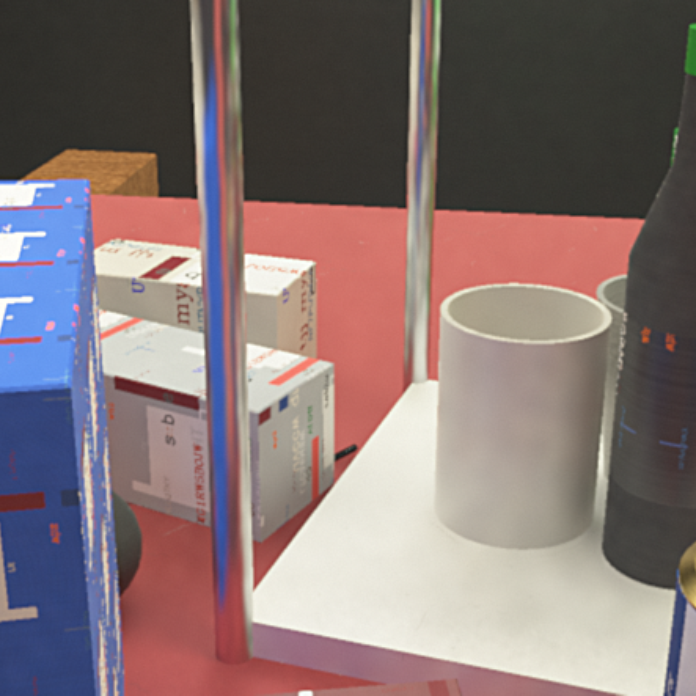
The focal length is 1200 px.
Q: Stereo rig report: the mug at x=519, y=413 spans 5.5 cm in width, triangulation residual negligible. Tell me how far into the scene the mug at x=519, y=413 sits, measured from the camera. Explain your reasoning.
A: Real size = 5.5 cm (from the question)
Endpoints: (438, 413), (603, 420)
Size in pixels = √((603 − 438)² + (420 − 413)²) = 165 px
Depth = focal length × real size / size in pixels = 1200 × 5.5 / 165 = 40.0 cm
